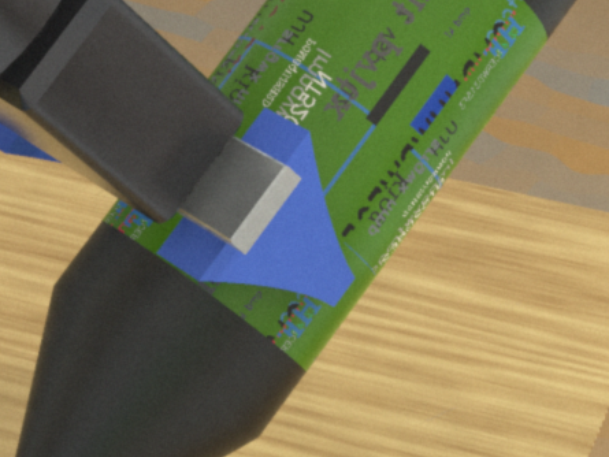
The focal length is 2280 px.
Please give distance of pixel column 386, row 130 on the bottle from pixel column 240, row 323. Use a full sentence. As the crow flies, pixel column 386, row 130 on the bottle to pixel column 240, row 323 is 55 mm.
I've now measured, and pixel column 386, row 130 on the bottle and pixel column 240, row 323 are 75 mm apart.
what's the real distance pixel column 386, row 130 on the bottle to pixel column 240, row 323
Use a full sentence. The segment joining pixel column 386, row 130 on the bottle and pixel column 240, row 323 has a length of 75 mm.
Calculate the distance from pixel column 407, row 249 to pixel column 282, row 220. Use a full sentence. Going straight from pixel column 407, row 249 to pixel column 282, row 220 covers 339 mm.
